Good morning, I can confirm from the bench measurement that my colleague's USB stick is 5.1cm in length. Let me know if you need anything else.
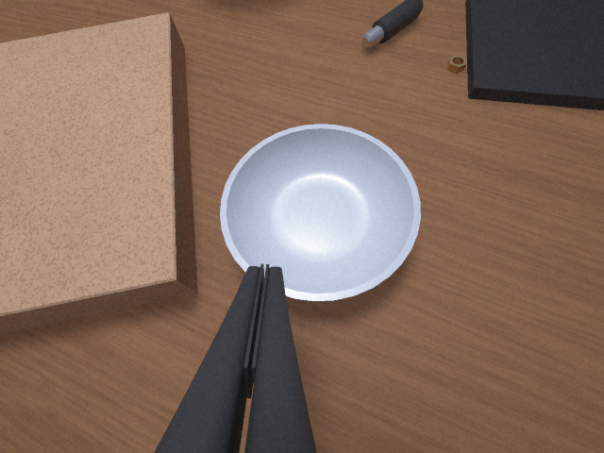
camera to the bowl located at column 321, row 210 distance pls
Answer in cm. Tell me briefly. It's roughly 16cm from the lens.
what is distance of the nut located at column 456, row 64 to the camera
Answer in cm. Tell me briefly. Around 19.6cm.
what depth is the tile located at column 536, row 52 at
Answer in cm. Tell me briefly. 19.2cm, roughly.
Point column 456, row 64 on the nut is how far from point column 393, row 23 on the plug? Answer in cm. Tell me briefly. It comes to 4.9cm.
